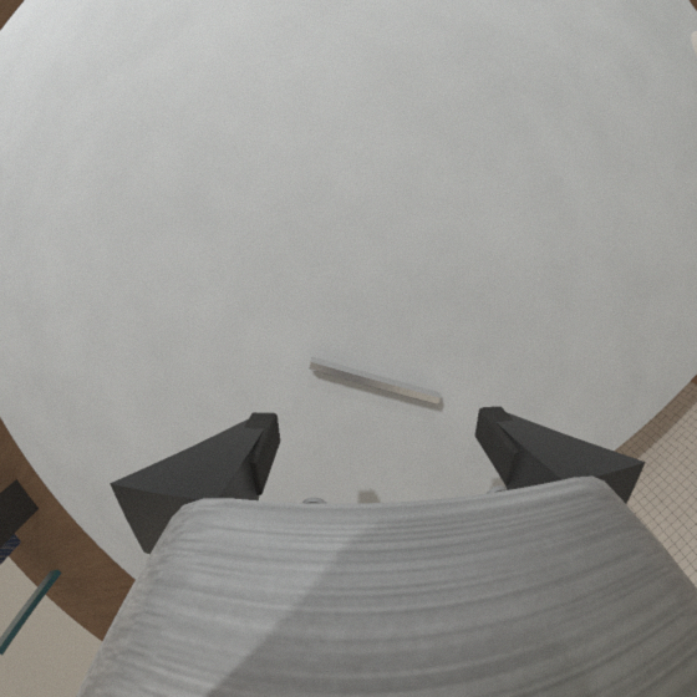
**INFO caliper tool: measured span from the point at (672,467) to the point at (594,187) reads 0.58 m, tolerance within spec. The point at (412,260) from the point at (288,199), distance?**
0.072 m

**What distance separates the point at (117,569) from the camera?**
1.251 m

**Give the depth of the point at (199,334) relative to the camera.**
0.179 m

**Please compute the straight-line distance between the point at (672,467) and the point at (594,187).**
0.58 m

